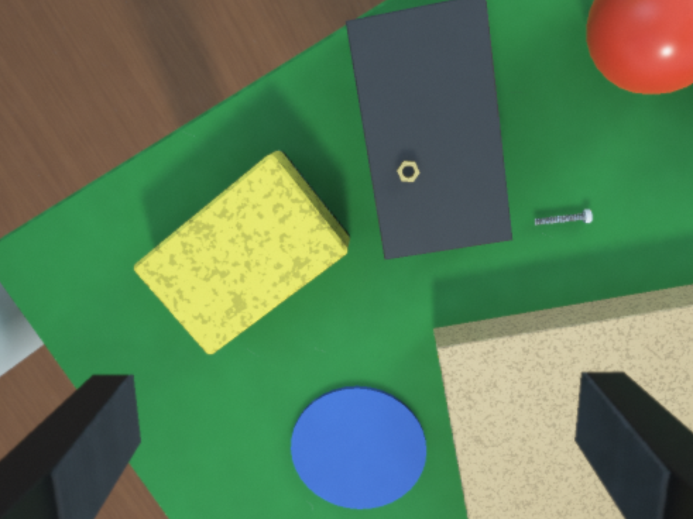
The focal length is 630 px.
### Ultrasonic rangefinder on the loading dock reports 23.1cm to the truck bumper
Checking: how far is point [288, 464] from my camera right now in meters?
0.422

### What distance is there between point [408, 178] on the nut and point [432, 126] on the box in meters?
0.028

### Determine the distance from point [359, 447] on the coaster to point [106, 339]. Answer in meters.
0.179

